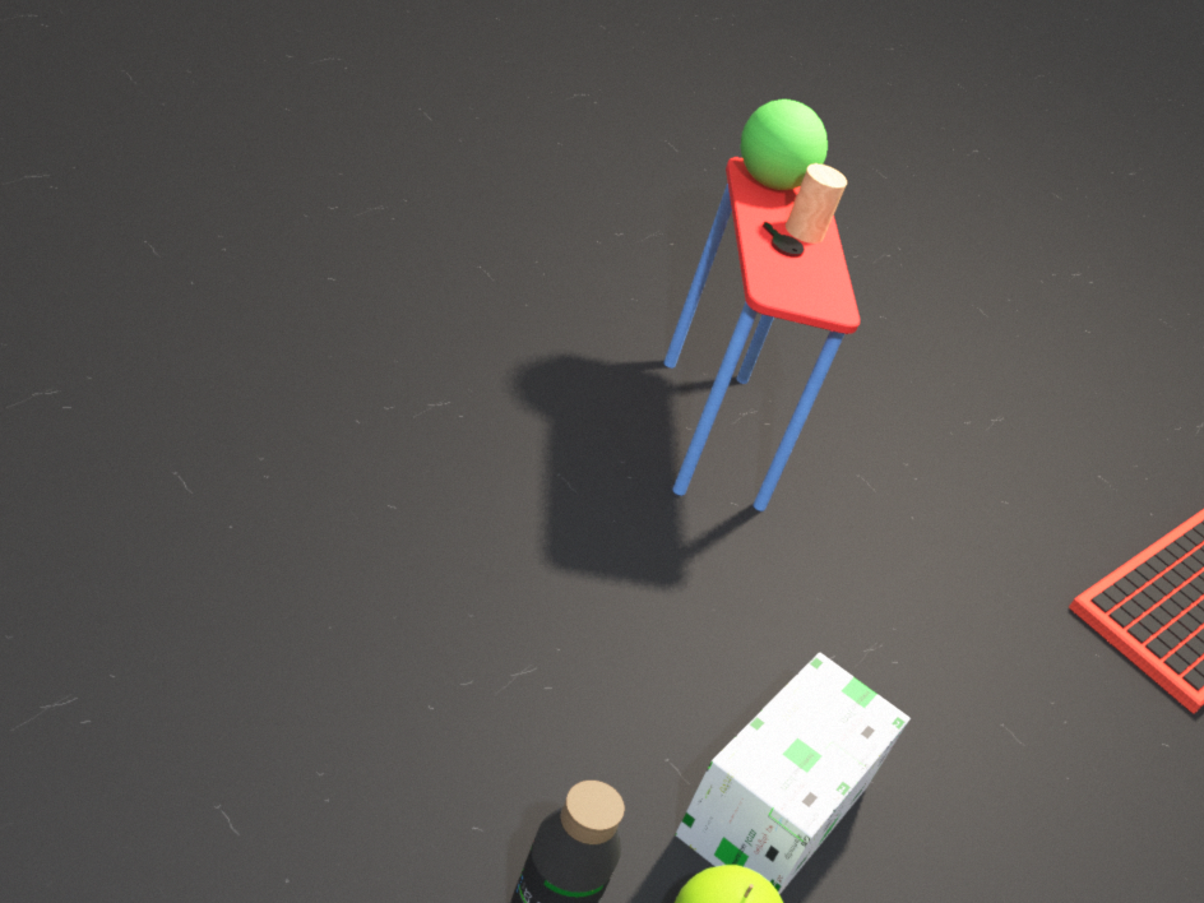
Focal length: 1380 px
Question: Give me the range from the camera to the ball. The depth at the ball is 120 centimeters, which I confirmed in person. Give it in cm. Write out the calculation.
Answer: Depth ≈ 120.0 cm (given)
Answer: 120.0 cm
